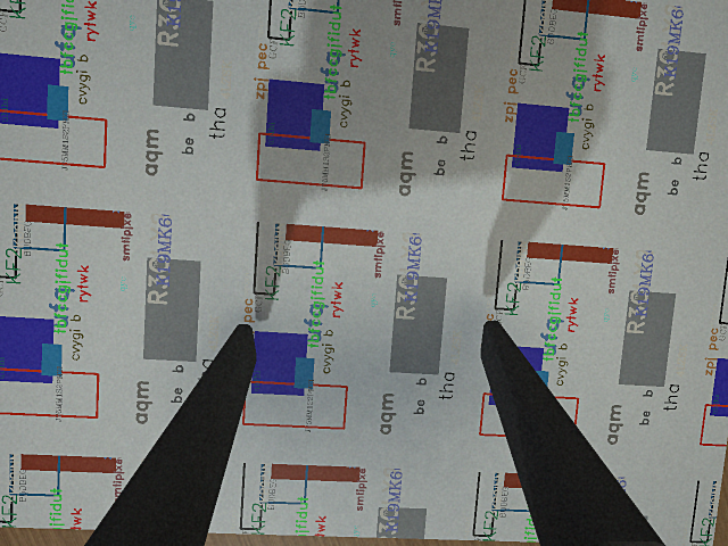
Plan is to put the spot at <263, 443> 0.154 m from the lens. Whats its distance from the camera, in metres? 0.179 m
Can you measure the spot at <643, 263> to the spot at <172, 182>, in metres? 0.174 m
